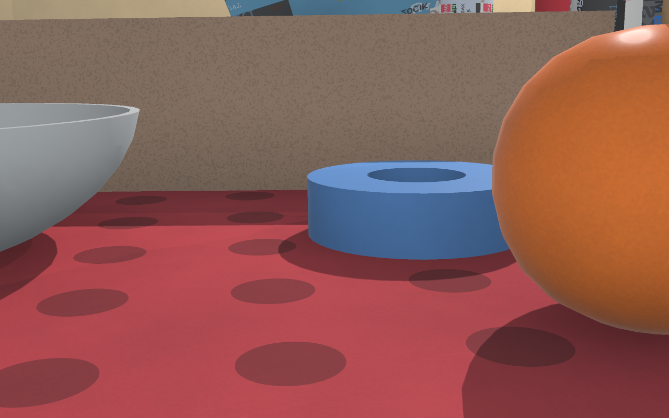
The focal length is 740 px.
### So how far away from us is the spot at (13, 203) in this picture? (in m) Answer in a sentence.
Along the camera's viewing axis, the spot at (13, 203) is 0.182 meters out.

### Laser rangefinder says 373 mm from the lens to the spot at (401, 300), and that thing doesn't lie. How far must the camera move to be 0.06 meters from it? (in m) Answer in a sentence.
That would be 0.313 meters.

